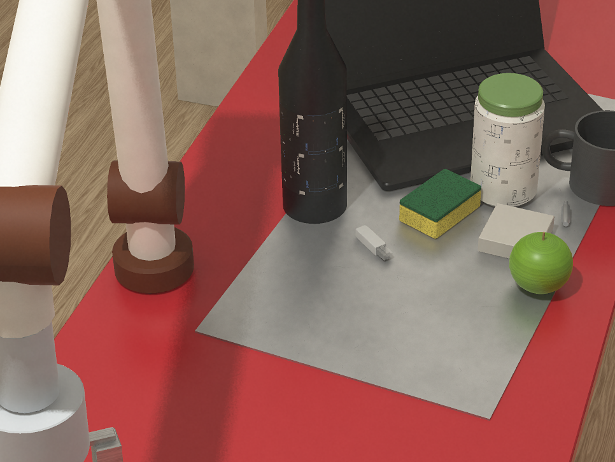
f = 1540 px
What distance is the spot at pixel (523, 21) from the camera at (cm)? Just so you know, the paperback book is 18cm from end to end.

205cm

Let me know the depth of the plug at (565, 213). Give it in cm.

178cm

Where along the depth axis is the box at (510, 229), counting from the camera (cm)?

174cm

